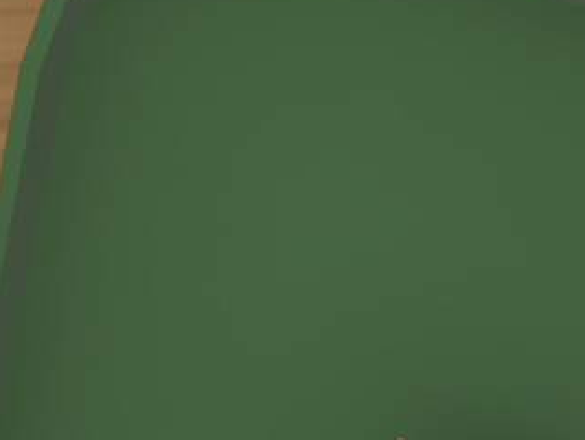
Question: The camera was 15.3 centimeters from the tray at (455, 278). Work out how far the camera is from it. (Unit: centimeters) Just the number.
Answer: 15.3

